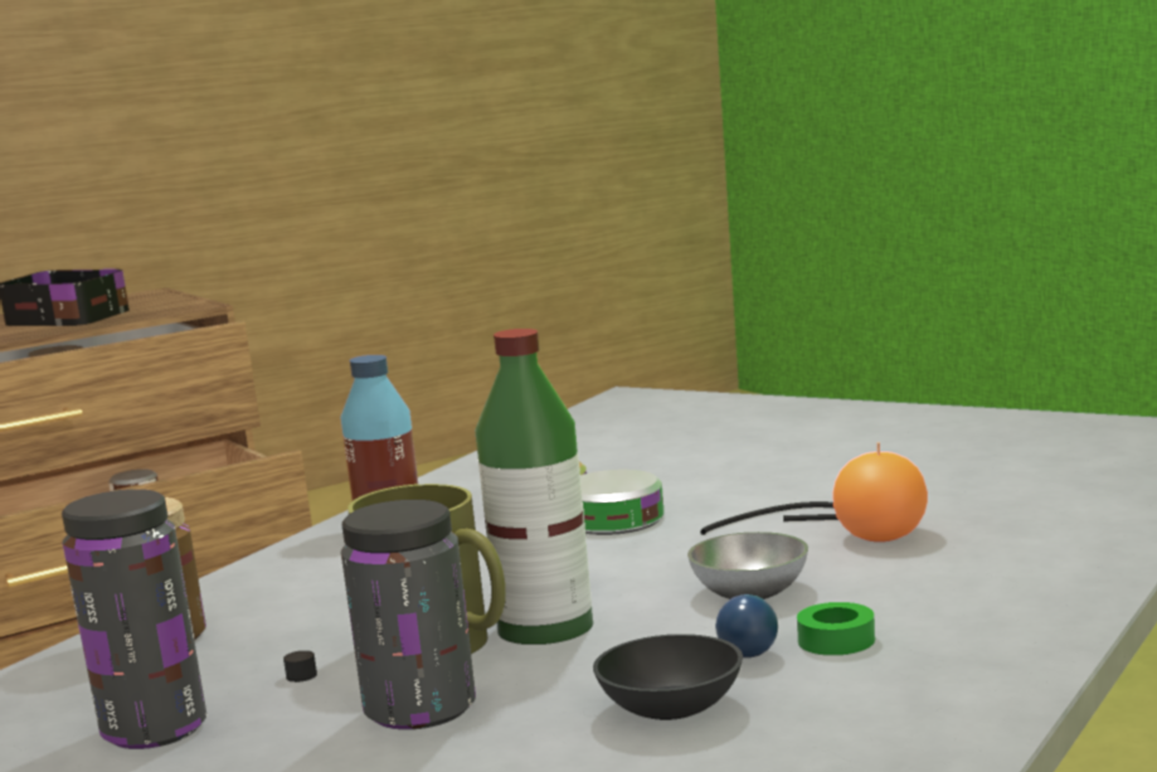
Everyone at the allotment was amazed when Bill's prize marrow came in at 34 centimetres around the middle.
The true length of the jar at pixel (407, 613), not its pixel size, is 14 centimetres.
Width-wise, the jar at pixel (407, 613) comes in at 7 centimetres.
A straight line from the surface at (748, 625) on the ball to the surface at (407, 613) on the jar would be 23 centimetres long.
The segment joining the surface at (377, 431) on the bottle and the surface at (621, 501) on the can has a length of 21 centimetres.
